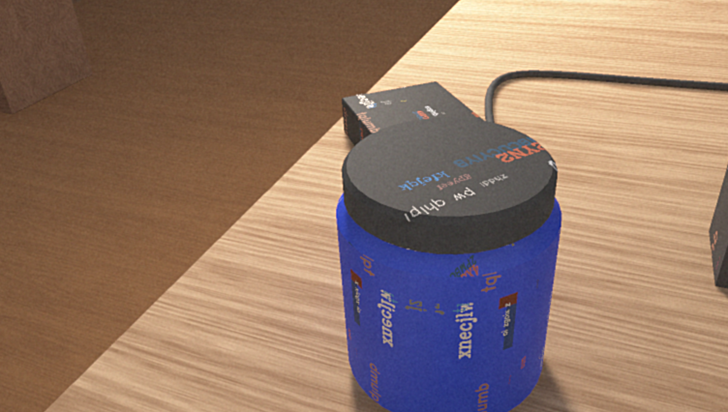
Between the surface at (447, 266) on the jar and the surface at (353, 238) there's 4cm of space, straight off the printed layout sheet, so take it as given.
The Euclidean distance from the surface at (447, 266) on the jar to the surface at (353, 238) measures 4cm.
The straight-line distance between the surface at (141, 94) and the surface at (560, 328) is 302cm.
